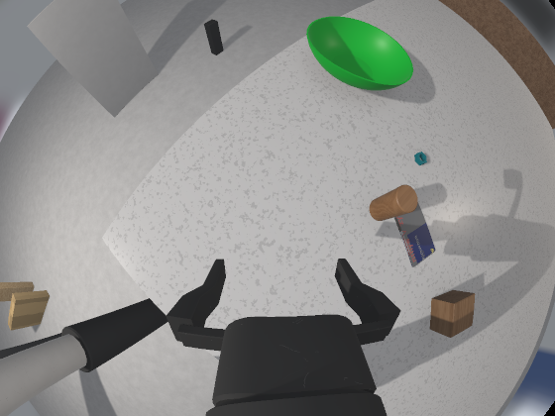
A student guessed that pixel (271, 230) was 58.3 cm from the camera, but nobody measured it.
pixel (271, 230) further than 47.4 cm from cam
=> No.
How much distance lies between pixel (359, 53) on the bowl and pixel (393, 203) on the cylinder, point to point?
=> About 32 cm.
